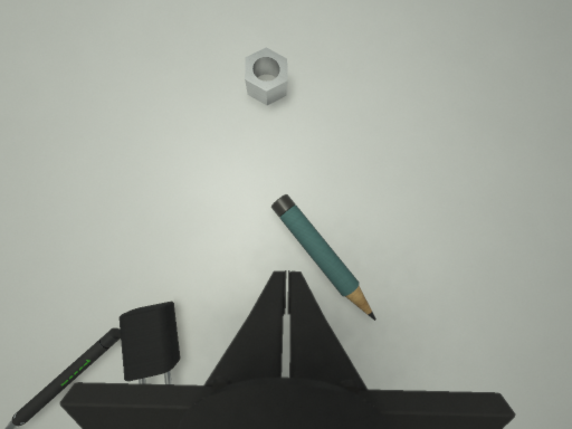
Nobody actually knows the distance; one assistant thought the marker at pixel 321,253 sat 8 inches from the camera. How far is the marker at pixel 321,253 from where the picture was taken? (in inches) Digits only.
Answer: 7
